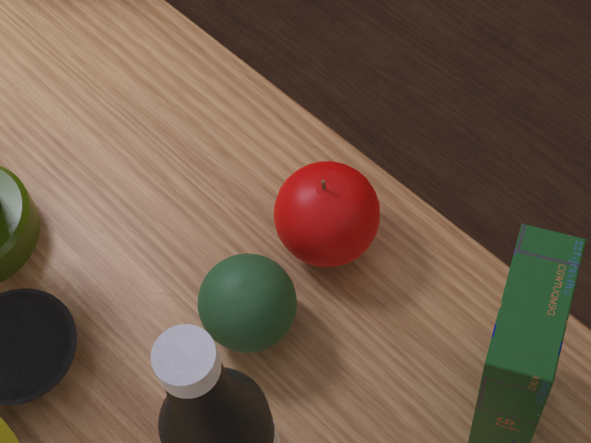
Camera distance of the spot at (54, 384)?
The spot at (54, 384) sits 69.1 cm from the camera.

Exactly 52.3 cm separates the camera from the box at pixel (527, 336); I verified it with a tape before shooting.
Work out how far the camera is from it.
The depth at the box at pixel (527, 336) is 52.3 cm.

